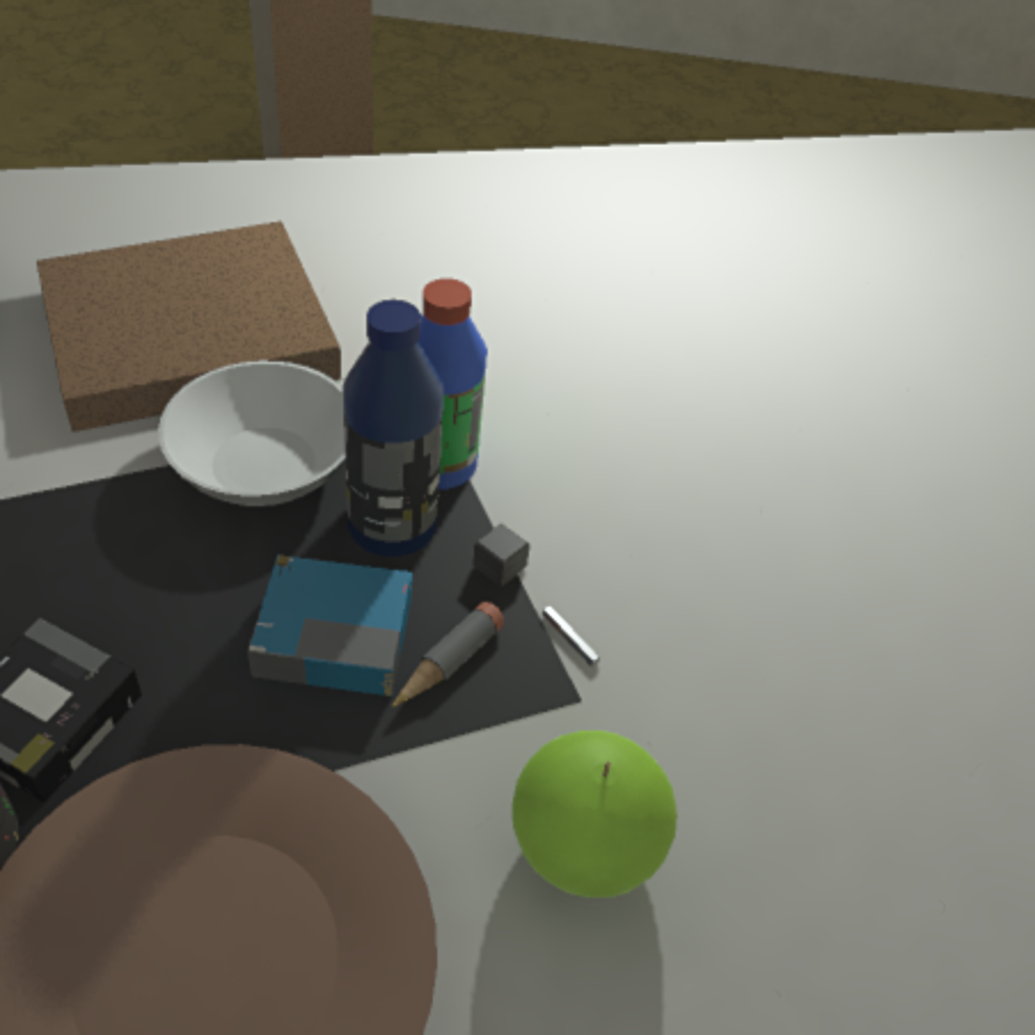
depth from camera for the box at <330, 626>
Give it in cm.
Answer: 62.7 cm
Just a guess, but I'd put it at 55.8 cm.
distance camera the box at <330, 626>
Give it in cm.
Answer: 62.7 cm
